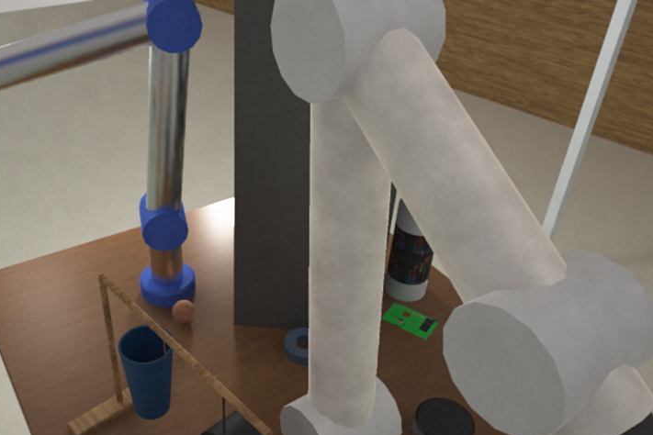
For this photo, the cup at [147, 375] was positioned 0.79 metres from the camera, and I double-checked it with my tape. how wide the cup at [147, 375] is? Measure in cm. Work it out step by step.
Depth = 79.0 cm (from the question)
Opposite edges: (126, 378), (172, 365)
Span in the image = sqrt((172 - 126)^2 + (378 - 365)^2) = 48 px
Focal length ≈ 650 px
Physical span = depth * span in the image / focal length = 79.0 * 48 / 650 = 5.8 cm
